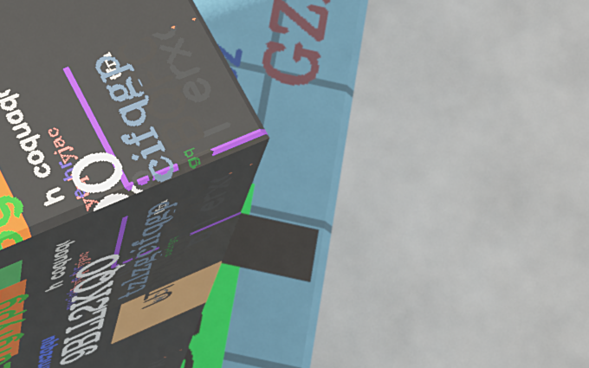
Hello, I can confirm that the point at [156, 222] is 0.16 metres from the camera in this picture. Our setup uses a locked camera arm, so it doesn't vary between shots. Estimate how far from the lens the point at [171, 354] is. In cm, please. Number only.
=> 20.6
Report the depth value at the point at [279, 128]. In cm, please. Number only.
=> 31.2
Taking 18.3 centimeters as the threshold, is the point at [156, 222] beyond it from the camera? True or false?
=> False
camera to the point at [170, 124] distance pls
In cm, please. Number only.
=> 15.3
